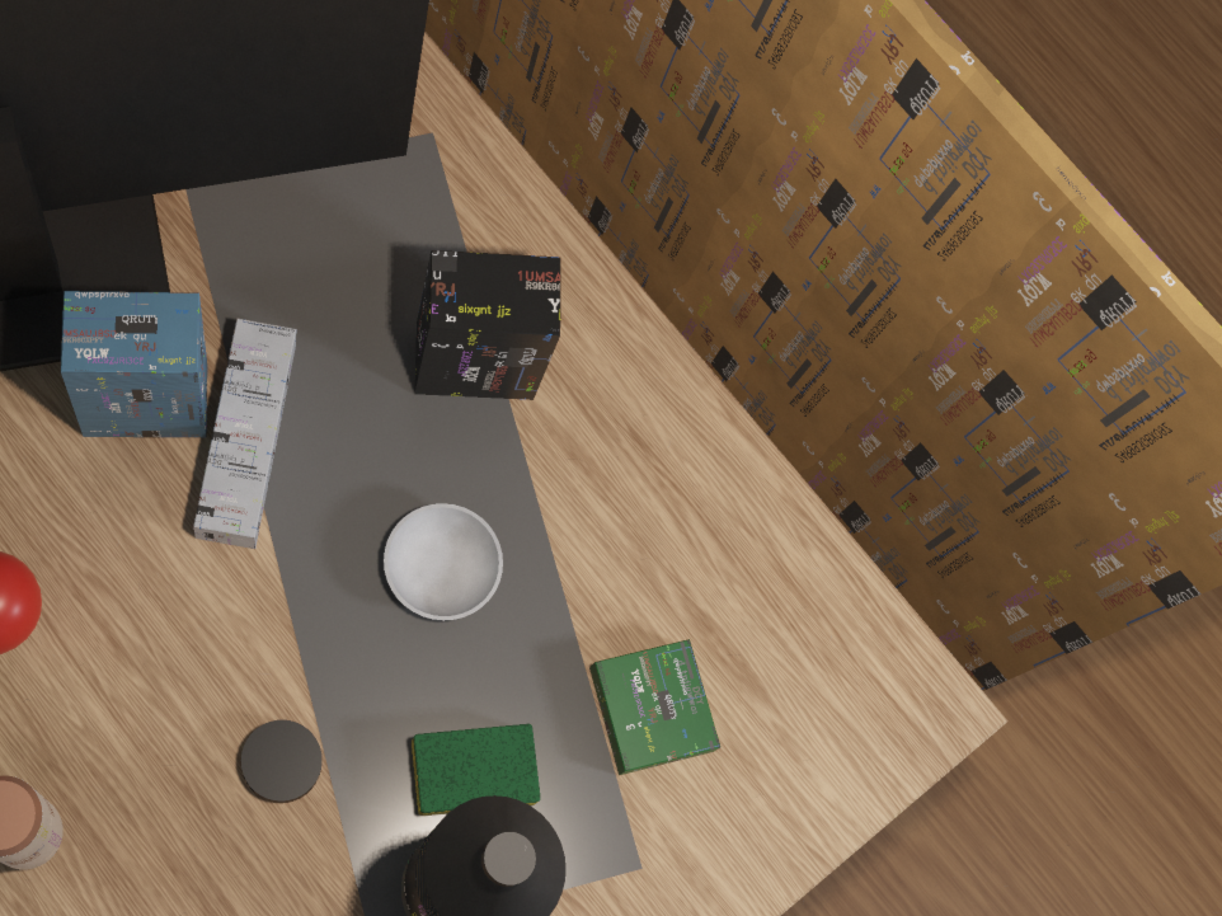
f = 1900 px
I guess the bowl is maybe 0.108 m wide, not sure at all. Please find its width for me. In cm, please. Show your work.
Depth ≈ 144.5 cm
Edges: (401, 520), (484, 603)
Size in the image = √((484 - 401)² + (603 - 520)²) = 117 px
True size = depth × size in the image / focal length = 144.5 × 117 / 1900 = 8.9 cm
